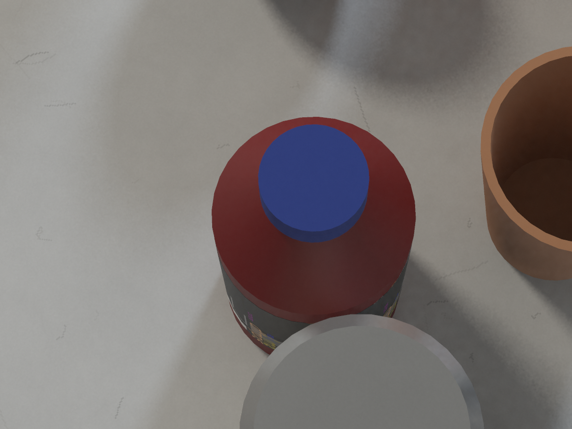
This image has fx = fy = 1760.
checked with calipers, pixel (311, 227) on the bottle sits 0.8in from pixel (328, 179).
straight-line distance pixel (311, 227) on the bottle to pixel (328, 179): 0.8in
